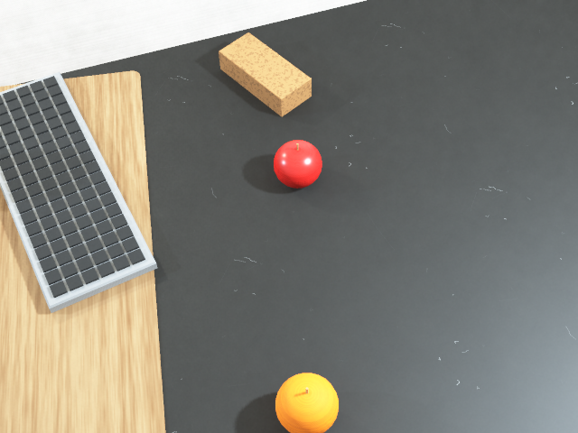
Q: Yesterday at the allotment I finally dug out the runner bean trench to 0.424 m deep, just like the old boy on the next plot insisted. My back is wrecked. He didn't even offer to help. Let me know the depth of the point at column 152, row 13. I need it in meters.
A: Approximately 1.42 m.
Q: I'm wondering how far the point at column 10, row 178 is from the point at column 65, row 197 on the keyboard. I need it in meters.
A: It's about 0.08 m.
